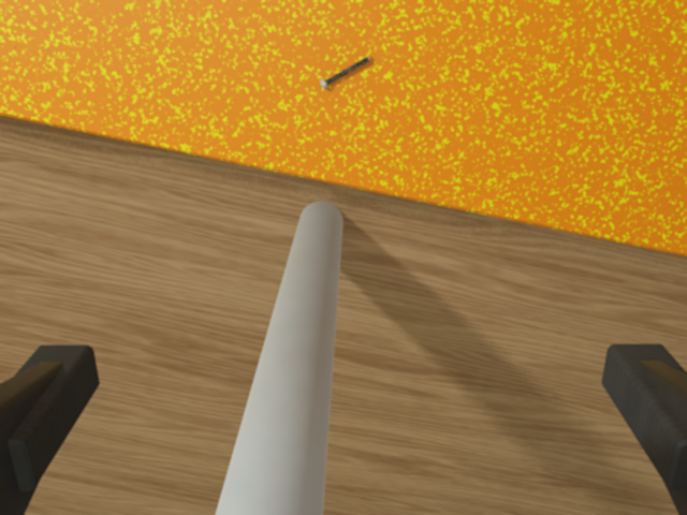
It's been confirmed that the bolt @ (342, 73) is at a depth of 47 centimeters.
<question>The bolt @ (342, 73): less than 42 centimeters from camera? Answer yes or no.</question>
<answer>No</answer>
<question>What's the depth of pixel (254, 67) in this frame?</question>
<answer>Depth: 47 centimeters.</answer>
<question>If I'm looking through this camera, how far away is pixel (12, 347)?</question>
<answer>That's 176 centimeters.</answer>
